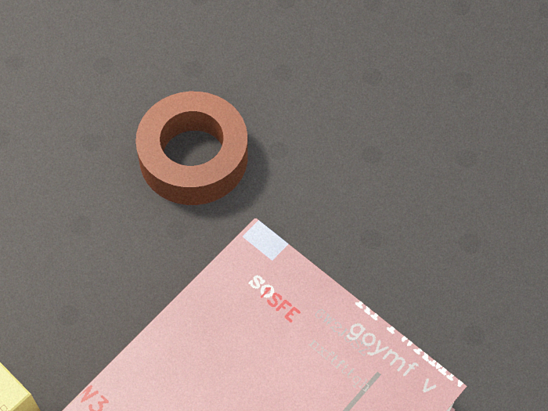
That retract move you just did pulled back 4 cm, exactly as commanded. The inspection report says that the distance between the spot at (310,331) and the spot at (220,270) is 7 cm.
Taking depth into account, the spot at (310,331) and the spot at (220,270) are 7 cm apart.
